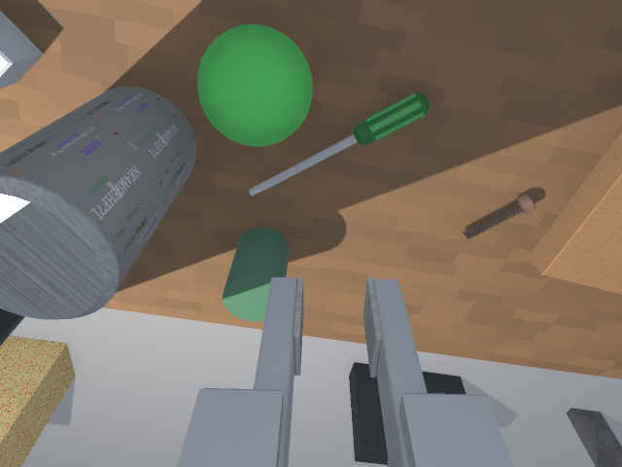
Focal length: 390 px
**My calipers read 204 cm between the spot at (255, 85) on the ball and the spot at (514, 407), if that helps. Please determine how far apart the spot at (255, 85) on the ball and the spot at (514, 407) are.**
204 cm

